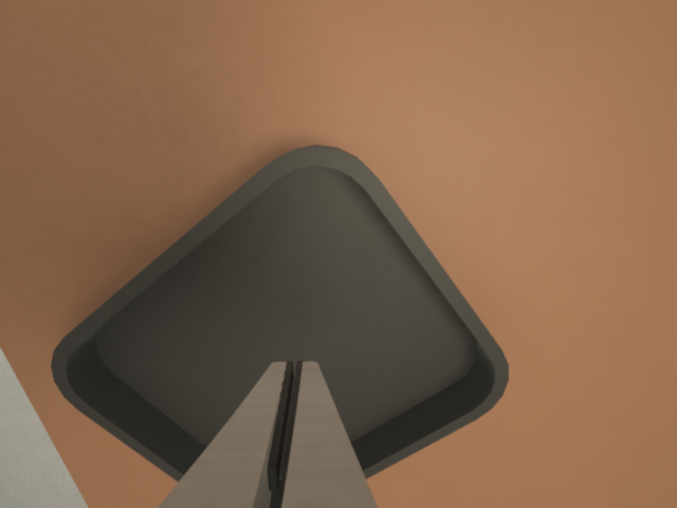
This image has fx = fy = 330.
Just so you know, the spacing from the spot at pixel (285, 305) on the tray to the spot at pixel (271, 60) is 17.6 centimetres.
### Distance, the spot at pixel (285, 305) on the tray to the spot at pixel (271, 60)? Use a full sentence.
Measured in 3D, the distance from the spot at pixel (285, 305) on the tray to the spot at pixel (271, 60) is 17.6 centimetres.

